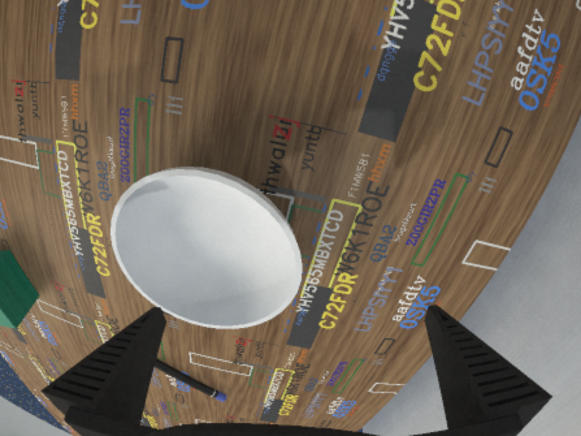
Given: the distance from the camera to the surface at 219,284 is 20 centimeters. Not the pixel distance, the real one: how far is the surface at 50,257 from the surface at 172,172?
17.9 centimeters
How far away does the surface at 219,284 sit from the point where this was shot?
20 centimeters
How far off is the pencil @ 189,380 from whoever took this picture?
28.4 centimeters
